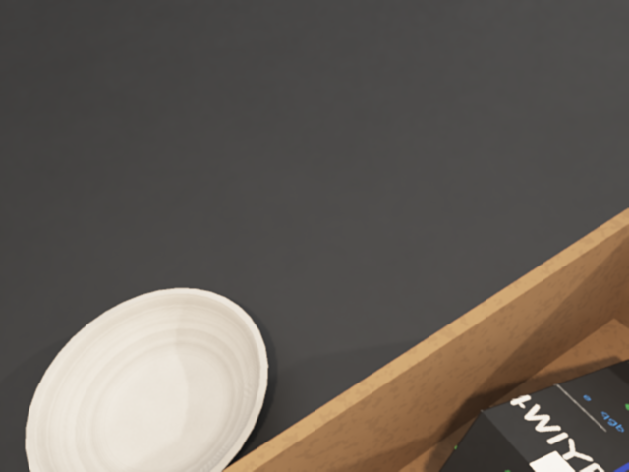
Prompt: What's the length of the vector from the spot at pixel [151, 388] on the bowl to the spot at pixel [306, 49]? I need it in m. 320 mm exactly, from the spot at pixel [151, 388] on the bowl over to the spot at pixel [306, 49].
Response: 0.32 m

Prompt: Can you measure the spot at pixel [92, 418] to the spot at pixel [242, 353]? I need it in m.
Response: about 0.075 m

